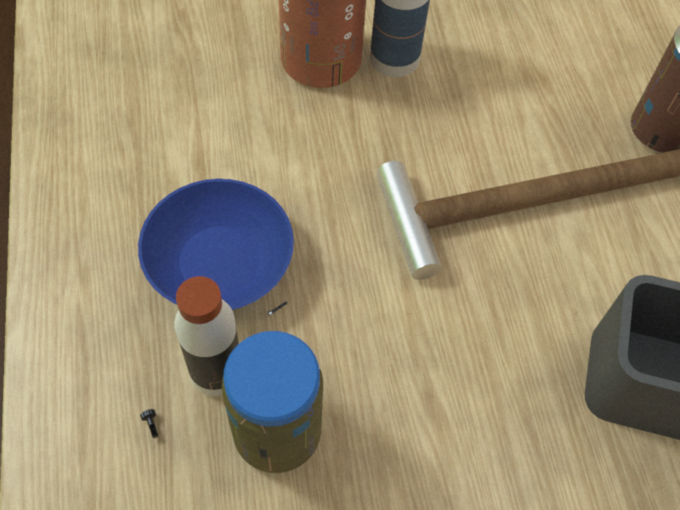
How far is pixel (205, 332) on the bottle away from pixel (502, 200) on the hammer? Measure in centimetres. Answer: 30.9 centimetres
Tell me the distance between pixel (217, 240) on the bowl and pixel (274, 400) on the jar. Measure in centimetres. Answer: 23.1 centimetres
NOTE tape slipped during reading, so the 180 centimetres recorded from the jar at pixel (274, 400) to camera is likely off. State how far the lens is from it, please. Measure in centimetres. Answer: 55.2 centimetres
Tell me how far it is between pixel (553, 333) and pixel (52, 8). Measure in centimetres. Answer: 60.1 centimetres
